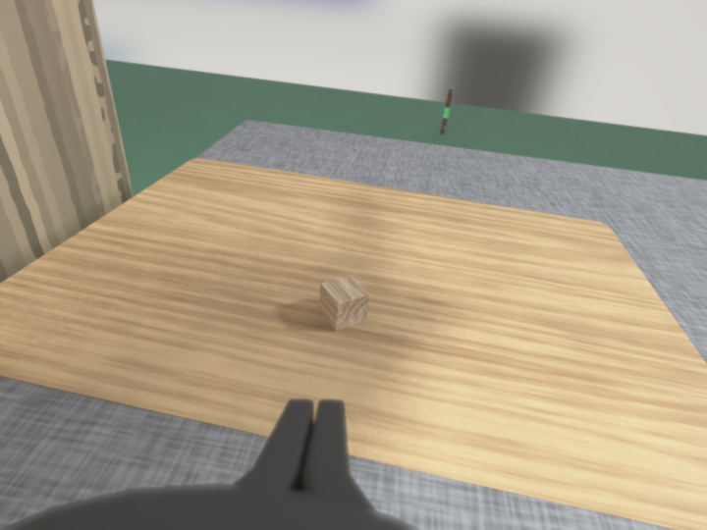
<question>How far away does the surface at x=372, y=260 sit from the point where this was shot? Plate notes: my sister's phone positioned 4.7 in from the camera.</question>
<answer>It's about 16 in away.</answer>
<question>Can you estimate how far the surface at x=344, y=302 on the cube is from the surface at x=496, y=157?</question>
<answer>About 21 in apart.</answer>
